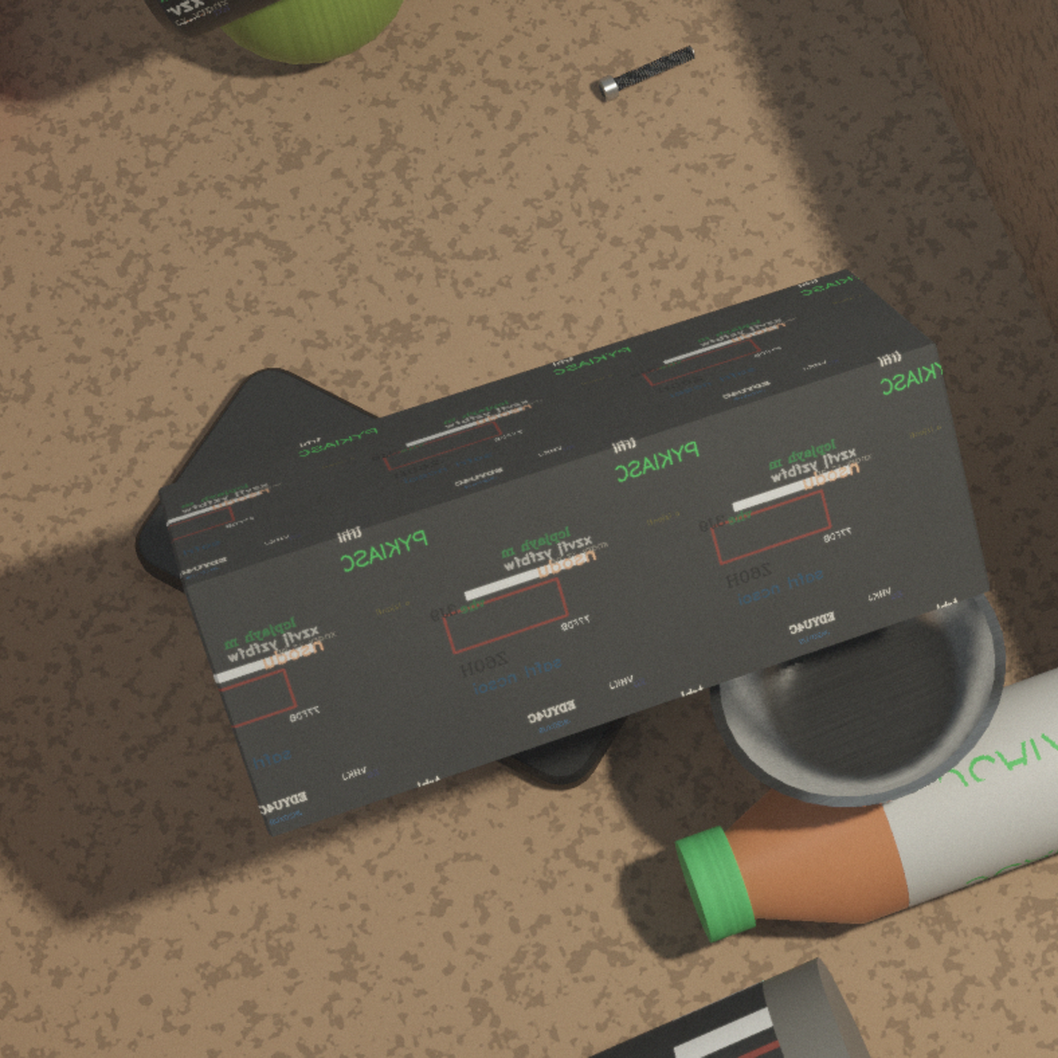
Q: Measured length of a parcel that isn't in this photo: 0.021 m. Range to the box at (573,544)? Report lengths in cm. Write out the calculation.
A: Physical span ≈ 19.6 cm
Opposite edges: (210, 664), (951, 417)
Span in pixels = √((951 − 210)² + (664 − 417)²) = 781 px
Focal length ≈ 2930 px
Distance from the camera = focal length × physical span ÷ span in pixels = 2930 × 19.6 ÷ 781 = 73.5 cm
